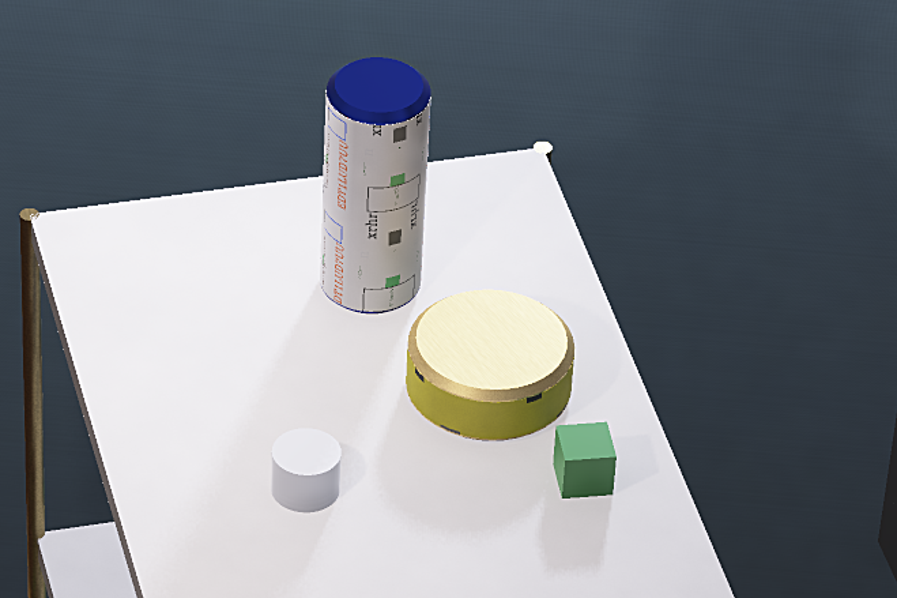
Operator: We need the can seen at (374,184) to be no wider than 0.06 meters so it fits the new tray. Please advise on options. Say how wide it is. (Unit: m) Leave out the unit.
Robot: 0.05
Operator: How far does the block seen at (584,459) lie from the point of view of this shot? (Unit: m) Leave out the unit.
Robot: 2.36
